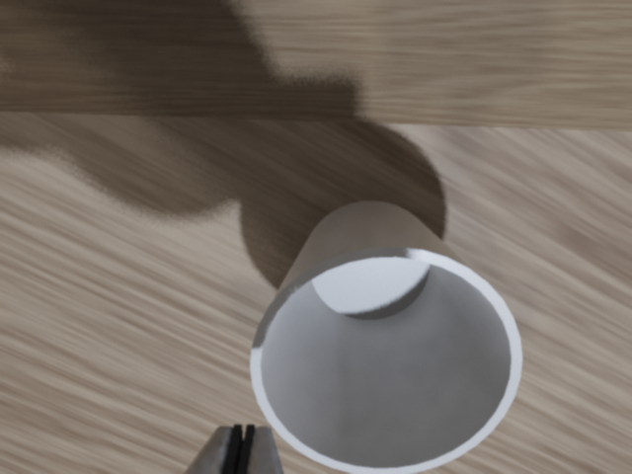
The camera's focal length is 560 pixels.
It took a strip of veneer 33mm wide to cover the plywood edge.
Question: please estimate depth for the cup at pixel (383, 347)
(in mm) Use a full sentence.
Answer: The z-distance from the camera to the cup at pixel (383, 347) is 225mm.

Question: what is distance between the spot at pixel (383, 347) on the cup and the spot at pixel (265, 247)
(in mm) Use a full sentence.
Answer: A string stretched from the spot at pixel (383, 347) on the cup to the spot at pixel (265, 247) would measure 63mm.

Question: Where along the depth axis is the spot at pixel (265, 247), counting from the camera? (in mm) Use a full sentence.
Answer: Seen from the camera, the spot at pixel (265, 247) lies at a depth of 233mm.

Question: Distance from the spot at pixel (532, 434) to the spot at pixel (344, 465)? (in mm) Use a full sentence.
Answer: The segment joining the spot at pixel (344, 465) and the spot at pixel (532, 434) has a length of 129mm.

